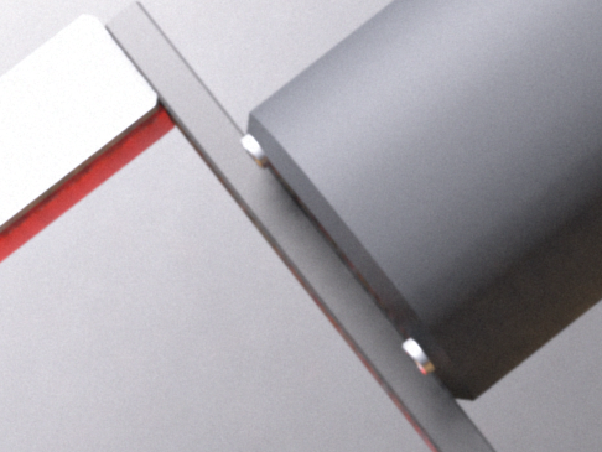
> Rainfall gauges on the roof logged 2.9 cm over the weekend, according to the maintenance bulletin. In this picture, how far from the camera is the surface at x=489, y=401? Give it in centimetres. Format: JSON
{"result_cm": 89.3}
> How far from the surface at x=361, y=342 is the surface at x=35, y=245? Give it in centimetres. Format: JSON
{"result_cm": 39.6}
